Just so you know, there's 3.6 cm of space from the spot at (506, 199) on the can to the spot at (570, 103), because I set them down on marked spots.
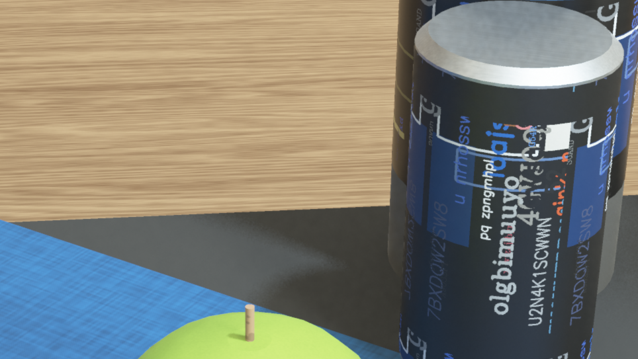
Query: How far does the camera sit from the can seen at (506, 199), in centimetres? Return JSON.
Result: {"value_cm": 51.7}
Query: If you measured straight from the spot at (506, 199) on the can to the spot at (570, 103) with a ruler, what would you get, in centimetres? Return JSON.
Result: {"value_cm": 3.6}
